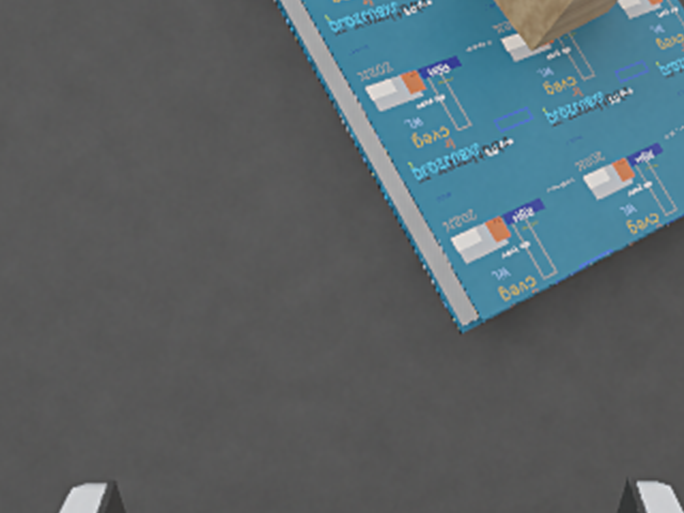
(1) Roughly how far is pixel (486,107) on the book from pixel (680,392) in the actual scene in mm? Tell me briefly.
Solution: Straight-line distance, pixel (486,107) on the book to pixel (680,392): 122 millimeters.
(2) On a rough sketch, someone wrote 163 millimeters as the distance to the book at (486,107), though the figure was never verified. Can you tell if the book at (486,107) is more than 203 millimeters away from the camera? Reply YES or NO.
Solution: YES
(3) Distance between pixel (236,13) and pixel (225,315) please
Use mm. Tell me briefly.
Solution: Straight-line distance, pixel (236,13) to pixel (225,315): 108 millimeters.
